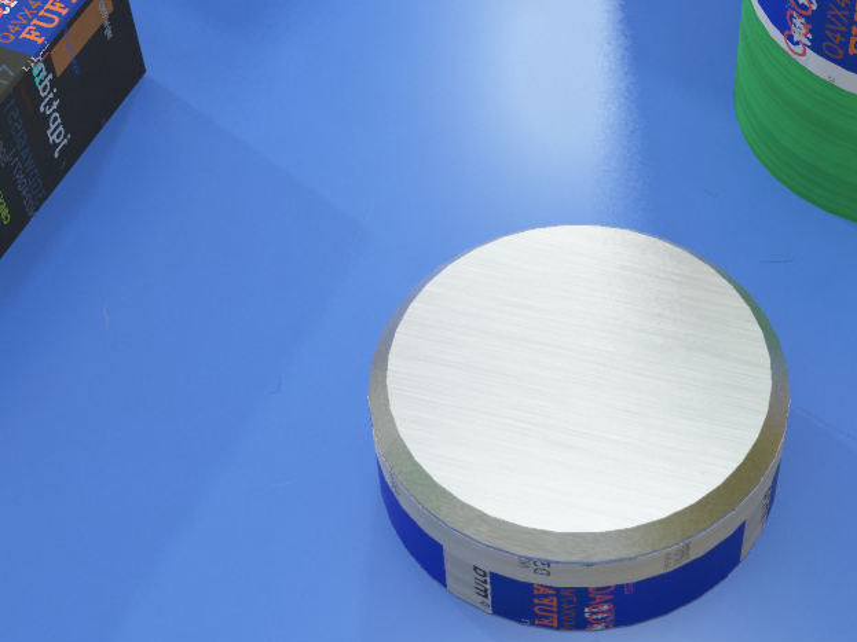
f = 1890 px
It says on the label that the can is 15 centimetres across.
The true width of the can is 15 centimetres.
